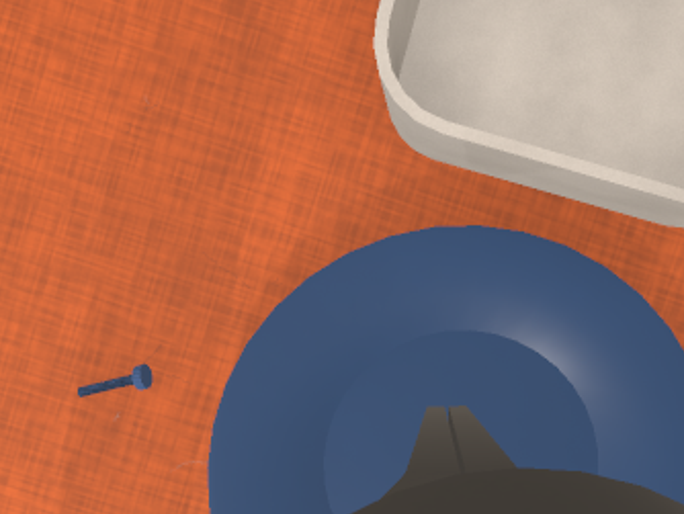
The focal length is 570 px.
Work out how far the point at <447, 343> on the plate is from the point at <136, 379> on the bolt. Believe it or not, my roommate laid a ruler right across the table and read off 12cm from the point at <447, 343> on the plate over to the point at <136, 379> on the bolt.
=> You said it's 12cm.
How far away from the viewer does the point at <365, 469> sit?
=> The depth is 23.1cm.
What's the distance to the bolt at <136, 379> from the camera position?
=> The camera is 23.5cm from the bolt at <136, 379>.
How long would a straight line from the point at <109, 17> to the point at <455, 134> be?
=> Straight line: 15.8cm.
